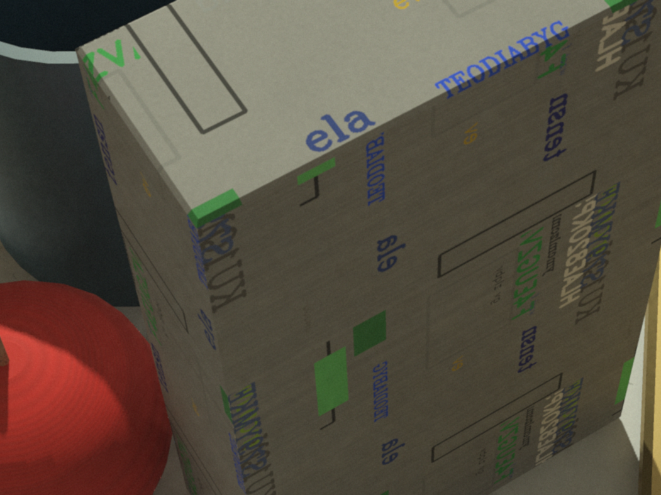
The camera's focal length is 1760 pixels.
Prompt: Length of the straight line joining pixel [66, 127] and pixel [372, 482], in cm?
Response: 9.8 centimetres

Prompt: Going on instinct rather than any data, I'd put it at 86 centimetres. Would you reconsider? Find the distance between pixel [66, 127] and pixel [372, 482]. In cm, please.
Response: 9.8 centimetres

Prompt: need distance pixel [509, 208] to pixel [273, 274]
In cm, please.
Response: 4.9 centimetres

